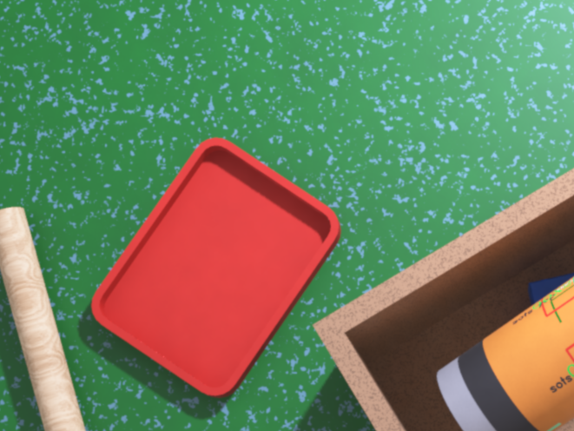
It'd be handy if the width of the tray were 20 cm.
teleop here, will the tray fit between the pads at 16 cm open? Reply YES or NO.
YES
